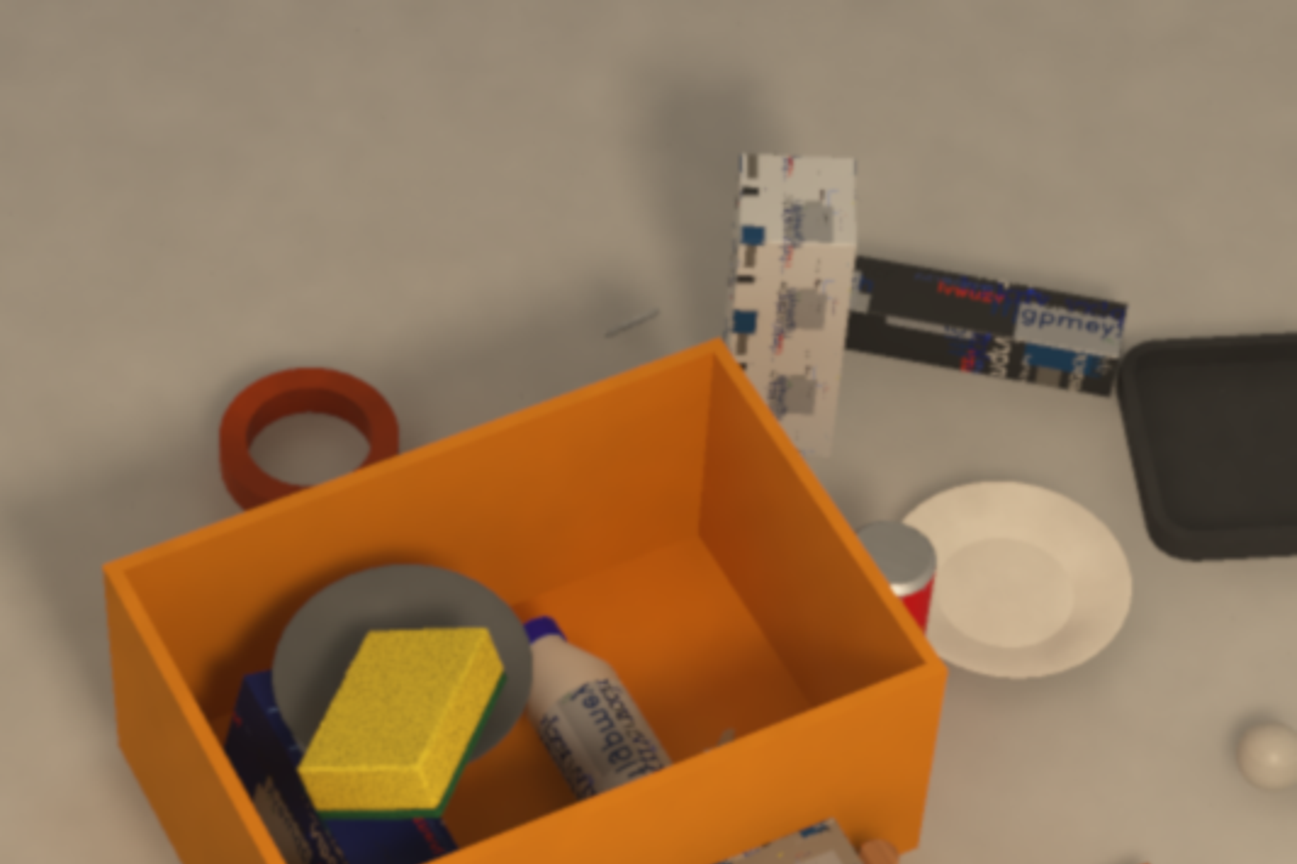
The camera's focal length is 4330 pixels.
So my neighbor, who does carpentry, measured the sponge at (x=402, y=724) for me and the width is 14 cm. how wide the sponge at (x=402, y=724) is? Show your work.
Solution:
True size = 14.0 cm (from the question)
Answer: 14.0 cm
